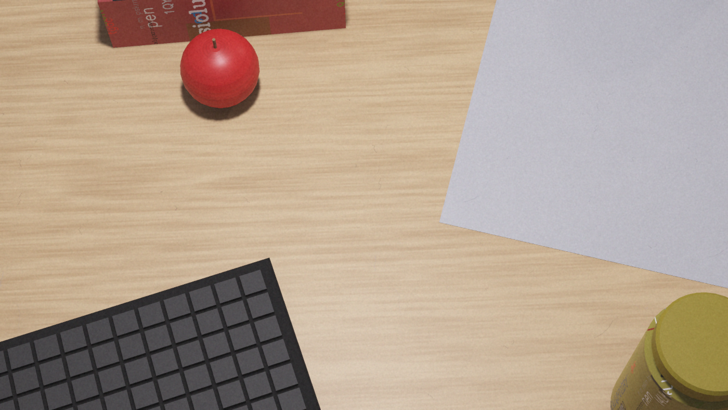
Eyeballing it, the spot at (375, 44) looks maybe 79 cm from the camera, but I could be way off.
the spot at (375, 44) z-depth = 94 cm
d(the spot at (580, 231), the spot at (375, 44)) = 23 cm
